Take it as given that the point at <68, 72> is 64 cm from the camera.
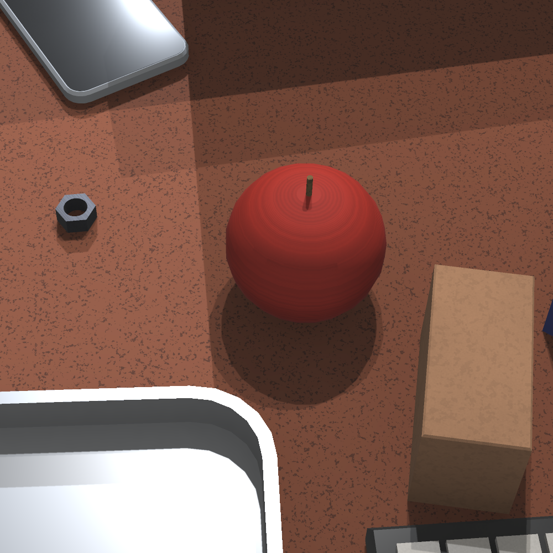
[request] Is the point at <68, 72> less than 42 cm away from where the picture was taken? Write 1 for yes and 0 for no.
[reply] 0
